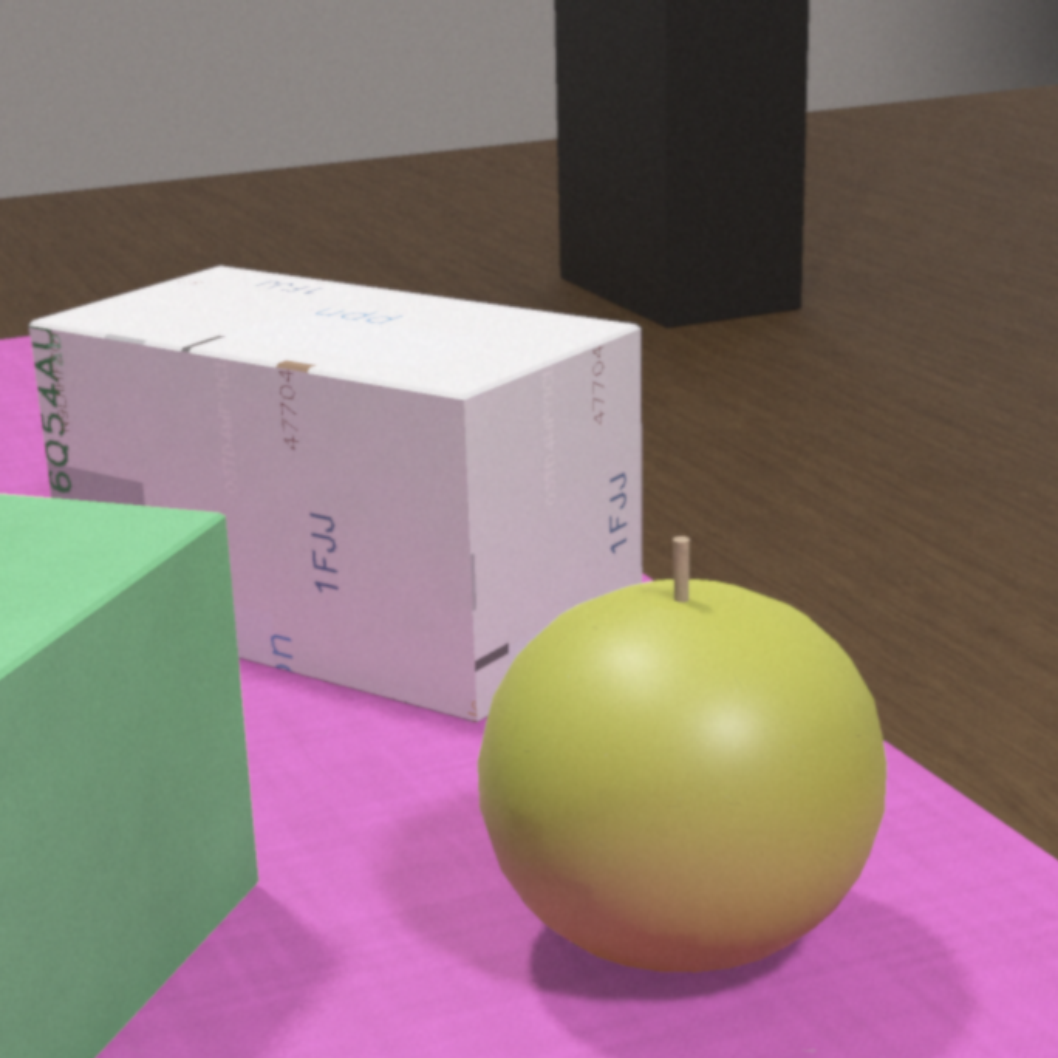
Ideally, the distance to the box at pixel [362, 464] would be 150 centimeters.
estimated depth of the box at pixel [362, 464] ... 45.3 centimeters
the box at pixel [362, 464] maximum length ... 14 centimeters
